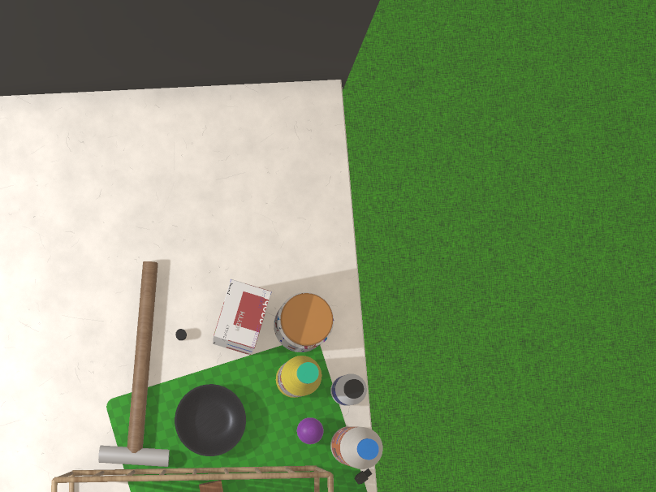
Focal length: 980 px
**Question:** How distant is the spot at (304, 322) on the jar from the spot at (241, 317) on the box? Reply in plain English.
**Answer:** Taking depth into account, the spot at (241, 317) on the box and the spot at (304, 322) on the jar are 0.11 metres apart.

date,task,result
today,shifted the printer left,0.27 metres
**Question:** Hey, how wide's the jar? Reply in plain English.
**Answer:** Measured across, the jar comes to 0.1 metres.

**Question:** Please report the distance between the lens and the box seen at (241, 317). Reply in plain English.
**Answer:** The camera sees the box seen at (241, 317) at a depth of 1.47 metres.

